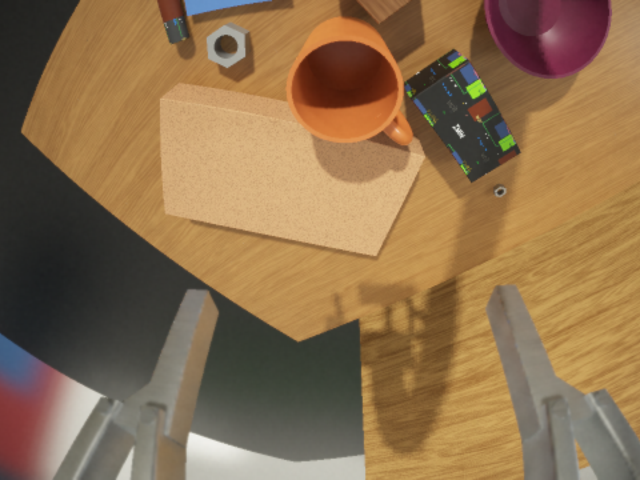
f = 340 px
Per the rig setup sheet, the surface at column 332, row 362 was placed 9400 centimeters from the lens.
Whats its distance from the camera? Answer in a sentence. I think there's been a mix-up: it looks like 209.7 centimeters, not 9400 centimeters.
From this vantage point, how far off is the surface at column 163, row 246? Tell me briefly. Somewhere near 42.3 centimeters.
